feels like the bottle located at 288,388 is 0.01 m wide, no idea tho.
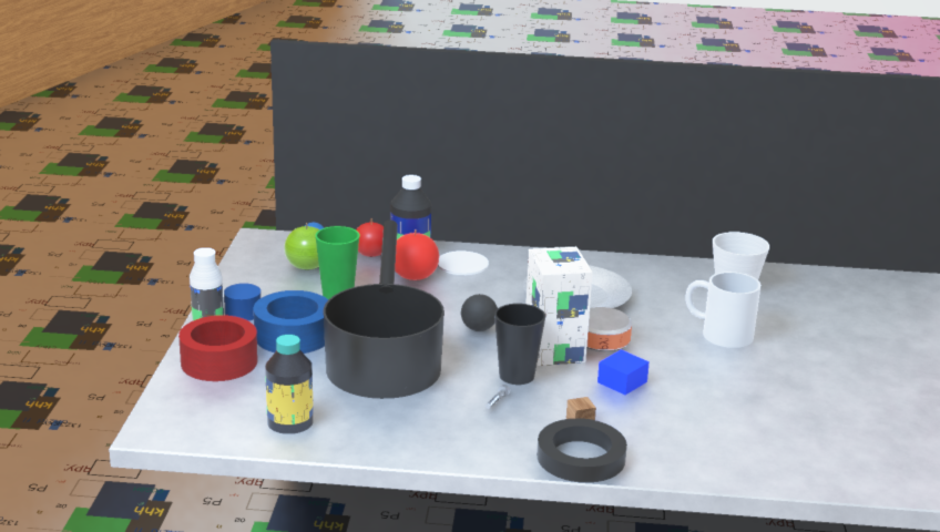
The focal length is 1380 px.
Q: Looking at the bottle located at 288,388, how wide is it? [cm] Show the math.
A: Depth ≈ 179.4 cm
Edge pixels: (266, 385), (312, 383)
Apparent span = sqrt((312 - 266)^2 + (385 - 383)^2) = 46 px
Physical span = depth * apparent span / focal length = 179.4 * 46 / 1380 = 6.0 cm
